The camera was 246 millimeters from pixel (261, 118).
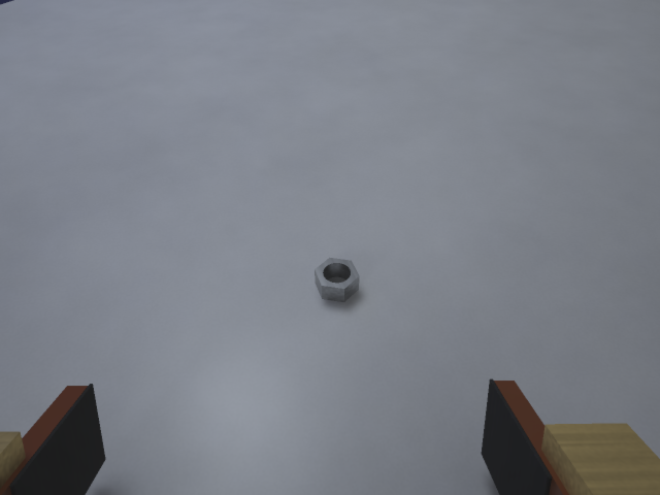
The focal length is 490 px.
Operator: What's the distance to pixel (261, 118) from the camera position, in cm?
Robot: 24.6
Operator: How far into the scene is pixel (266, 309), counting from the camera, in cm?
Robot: 15.5
